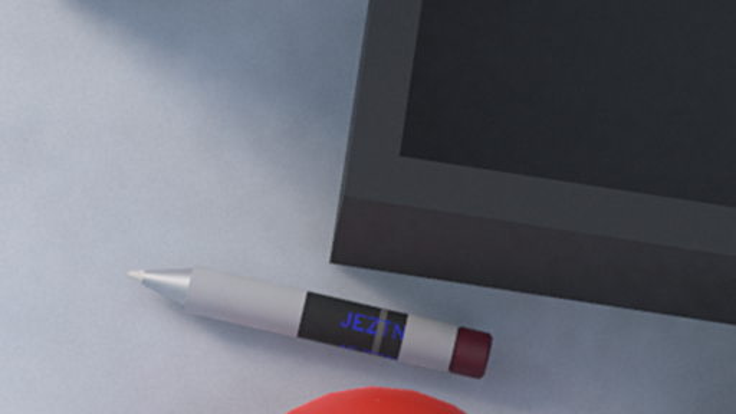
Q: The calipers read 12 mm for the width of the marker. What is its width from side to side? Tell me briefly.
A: 12 mm wide.
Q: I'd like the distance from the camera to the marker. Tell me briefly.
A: 813 mm.
